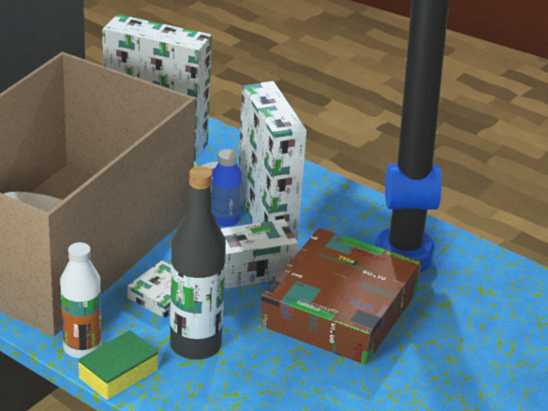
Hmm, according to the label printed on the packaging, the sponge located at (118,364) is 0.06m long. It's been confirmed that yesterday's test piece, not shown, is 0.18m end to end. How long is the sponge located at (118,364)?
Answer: 0.06m
